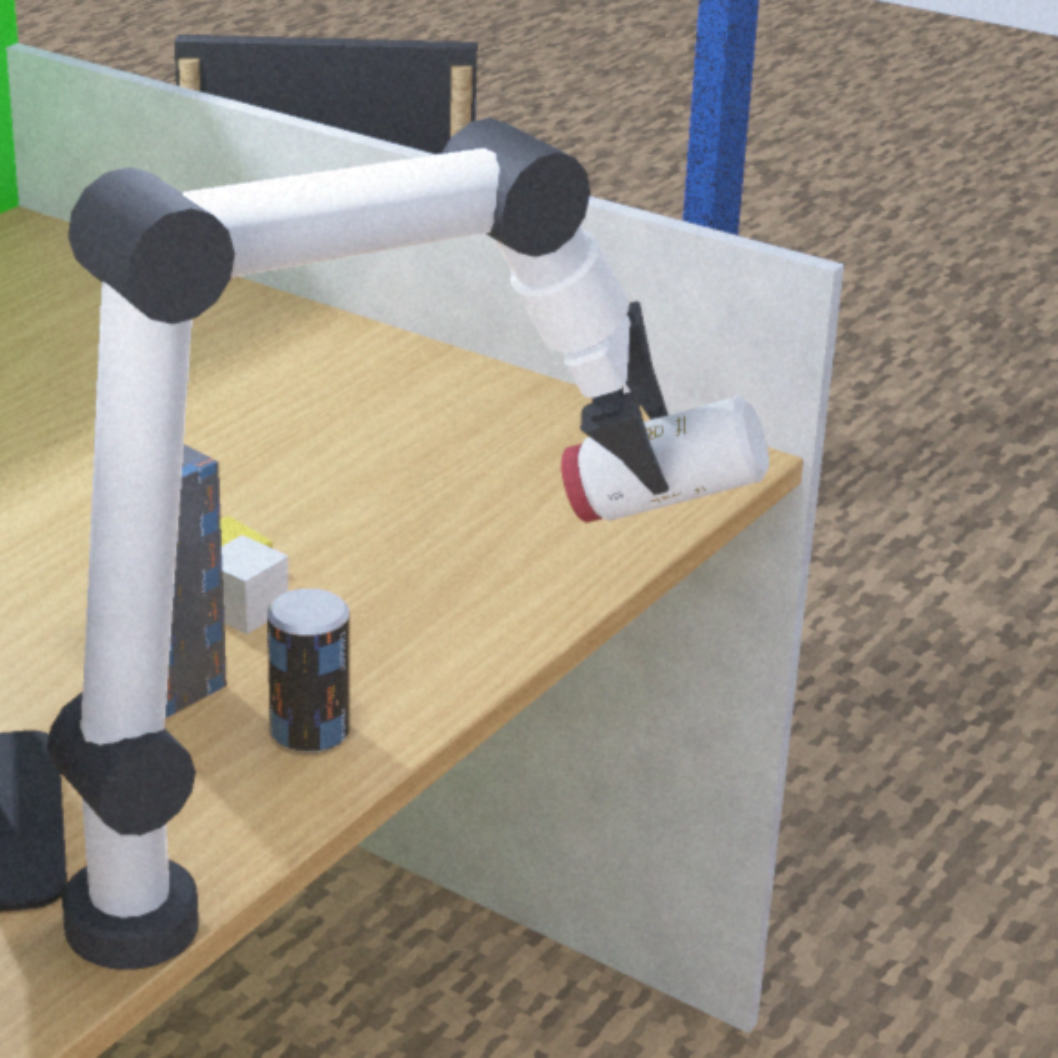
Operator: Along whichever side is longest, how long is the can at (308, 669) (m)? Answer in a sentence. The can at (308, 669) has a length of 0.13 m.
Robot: The longest visible dimension of the can at (308, 669) is 0.13 metres.
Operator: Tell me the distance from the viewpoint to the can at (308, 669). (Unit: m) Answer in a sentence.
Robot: The can at (308, 669) sits 1.75 metres from the camera.
